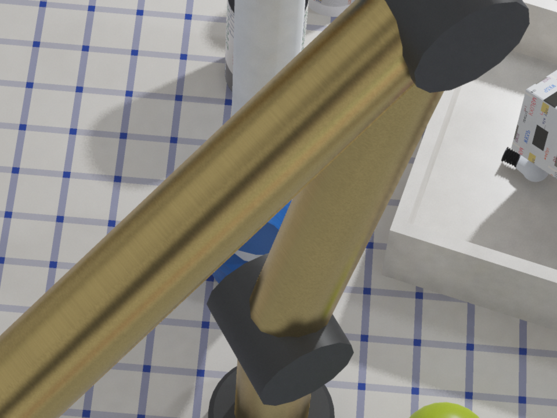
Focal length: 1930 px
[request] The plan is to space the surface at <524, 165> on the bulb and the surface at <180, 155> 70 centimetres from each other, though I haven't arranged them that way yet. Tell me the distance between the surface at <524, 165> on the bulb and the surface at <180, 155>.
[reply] around 28.7 centimetres
